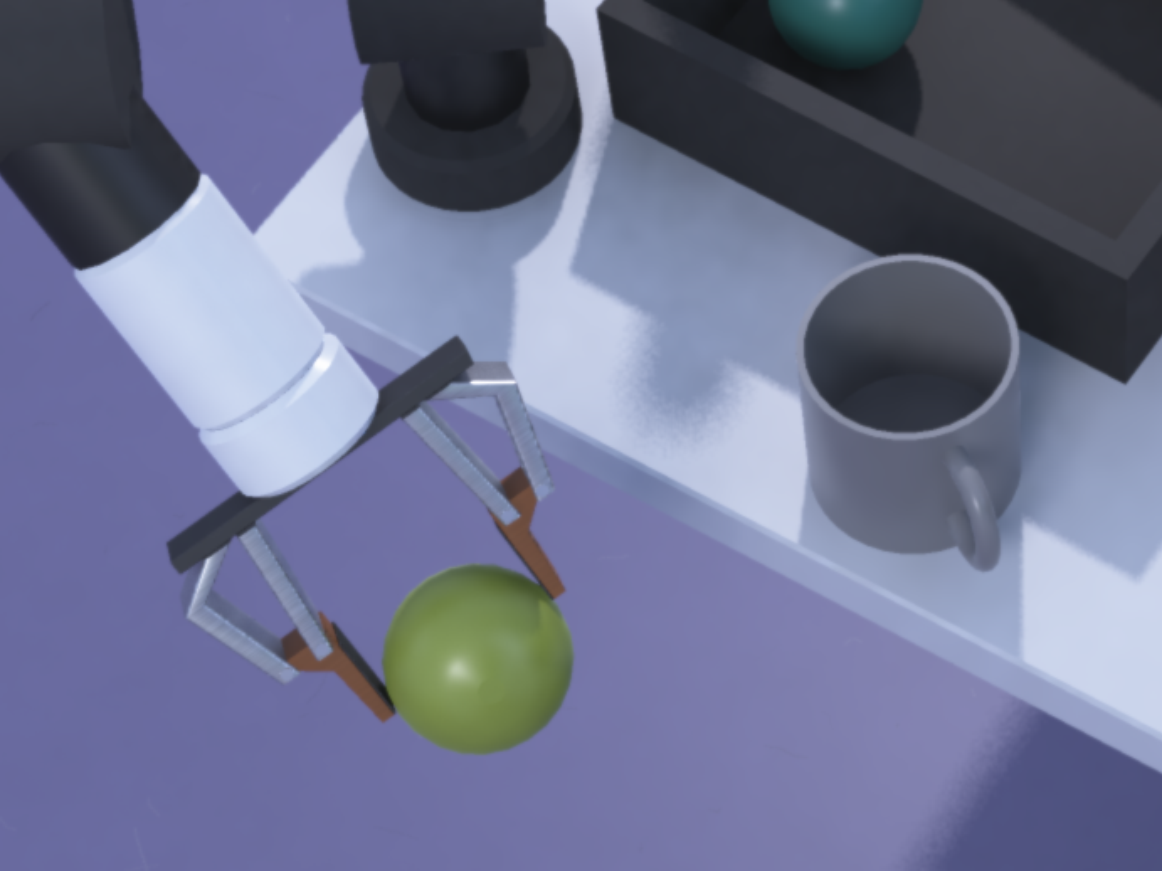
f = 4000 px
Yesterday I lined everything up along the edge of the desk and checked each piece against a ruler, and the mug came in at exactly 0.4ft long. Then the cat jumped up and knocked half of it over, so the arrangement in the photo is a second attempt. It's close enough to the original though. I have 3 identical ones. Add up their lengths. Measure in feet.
1.2ft

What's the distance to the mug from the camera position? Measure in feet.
5.5ft

